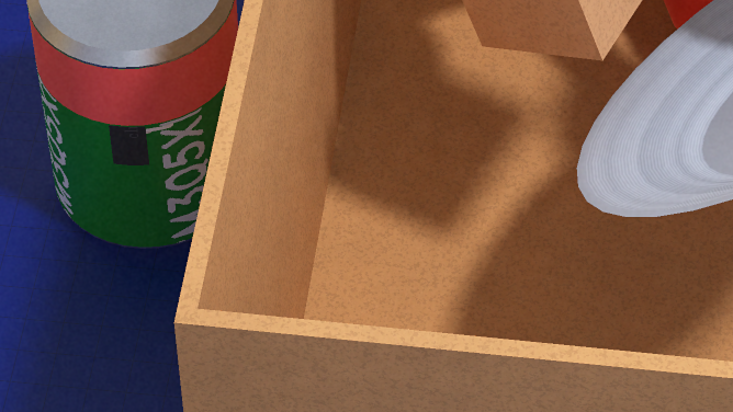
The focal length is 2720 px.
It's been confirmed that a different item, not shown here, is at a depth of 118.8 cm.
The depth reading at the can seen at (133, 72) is 94.7 cm.
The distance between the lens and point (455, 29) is 109.5 cm.
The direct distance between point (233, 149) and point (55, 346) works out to 24.7 cm.
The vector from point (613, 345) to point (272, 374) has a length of 27.5 cm.
